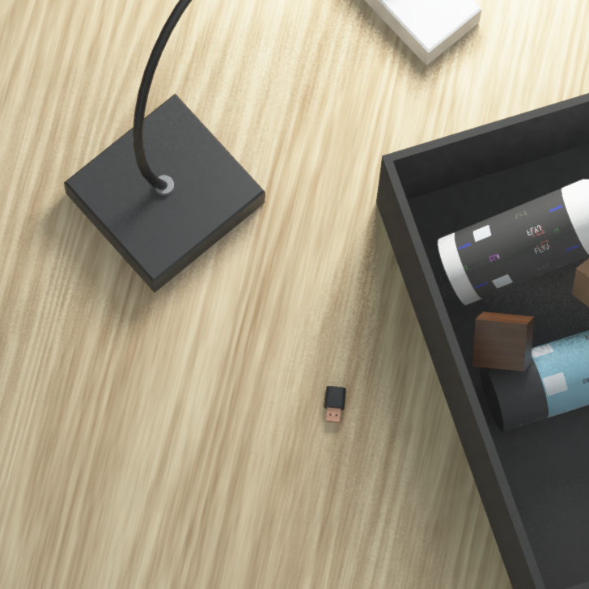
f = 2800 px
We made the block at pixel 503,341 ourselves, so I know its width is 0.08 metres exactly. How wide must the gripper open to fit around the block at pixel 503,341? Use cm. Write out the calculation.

Real size = 8.0 cm (as stated)
Answer: 8.0 cm
